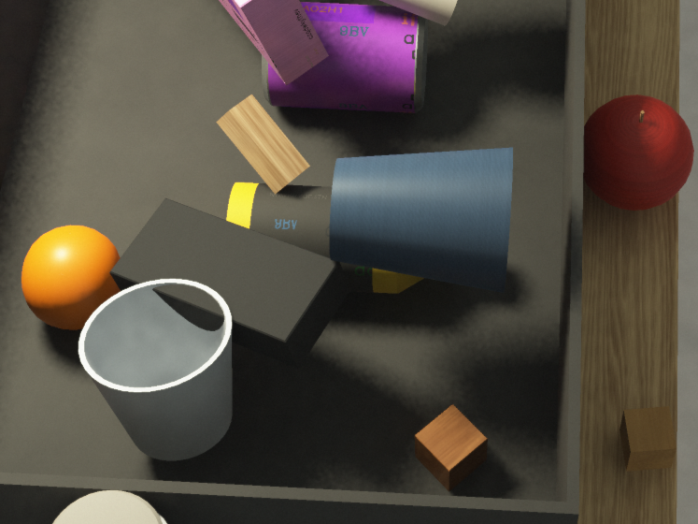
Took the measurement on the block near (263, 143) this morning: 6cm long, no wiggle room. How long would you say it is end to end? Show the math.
Physical size = 6.0 cm, as given
No estimate is needed, so the answer is 6.0 cm.
